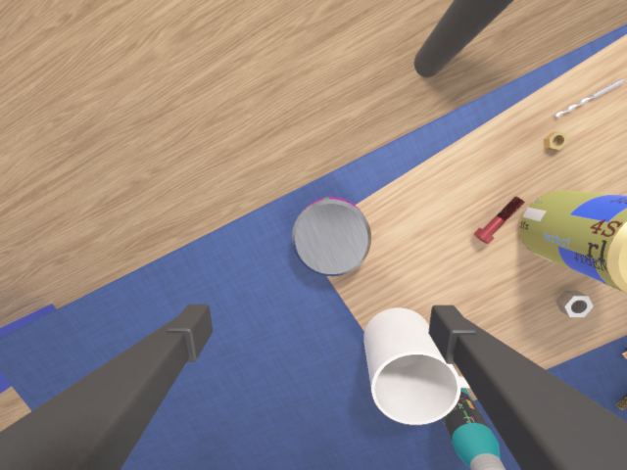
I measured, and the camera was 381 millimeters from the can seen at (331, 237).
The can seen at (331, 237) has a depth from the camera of 381 millimeters.
